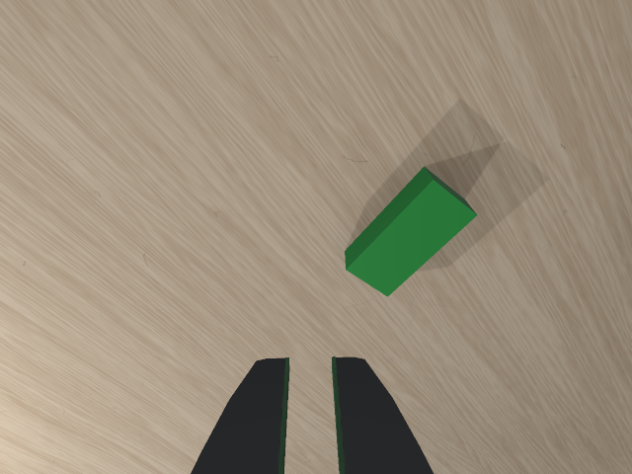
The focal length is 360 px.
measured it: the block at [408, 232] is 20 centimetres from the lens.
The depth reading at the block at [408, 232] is 20 centimetres.
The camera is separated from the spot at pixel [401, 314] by 26 centimetres.
